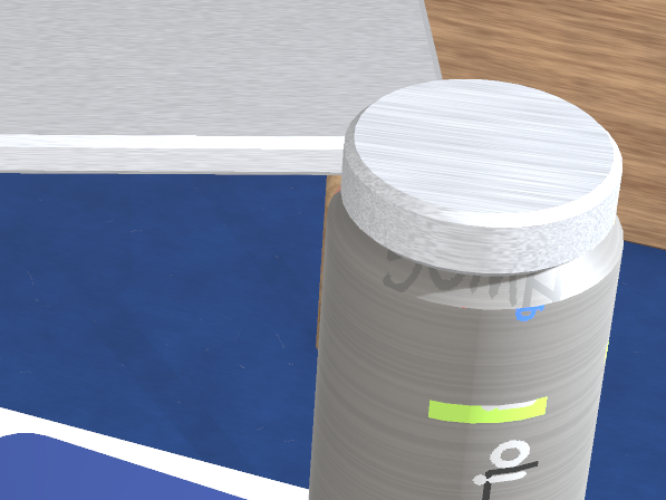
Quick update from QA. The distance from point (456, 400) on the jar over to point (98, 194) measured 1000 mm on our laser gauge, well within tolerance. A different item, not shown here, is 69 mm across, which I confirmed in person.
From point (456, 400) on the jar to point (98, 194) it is 1000 mm.
